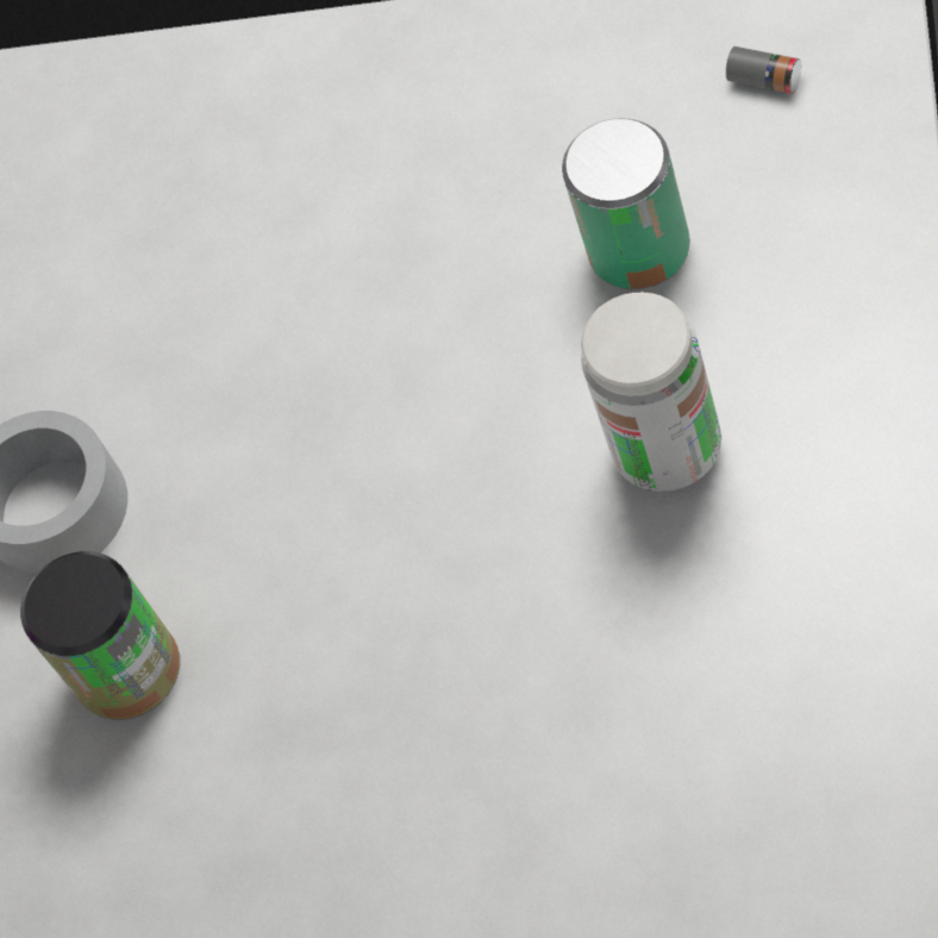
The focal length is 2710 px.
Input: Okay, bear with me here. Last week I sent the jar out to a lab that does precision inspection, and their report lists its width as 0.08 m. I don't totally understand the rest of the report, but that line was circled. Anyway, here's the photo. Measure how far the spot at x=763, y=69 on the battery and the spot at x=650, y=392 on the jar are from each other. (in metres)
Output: 0.38 m
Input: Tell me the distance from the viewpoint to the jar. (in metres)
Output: 1.85 m
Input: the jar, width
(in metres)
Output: 0.08 m
